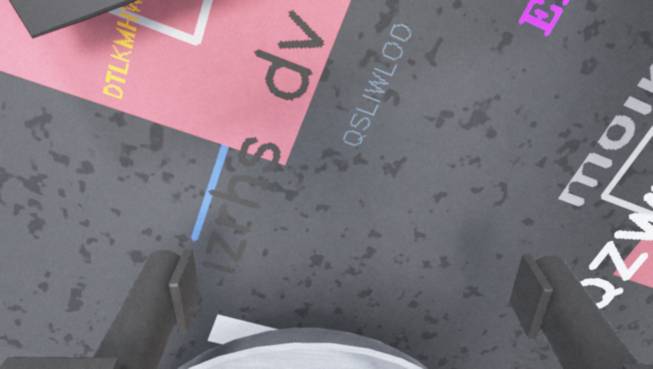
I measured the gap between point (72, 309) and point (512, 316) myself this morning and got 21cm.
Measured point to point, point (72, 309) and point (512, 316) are 21cm apart.
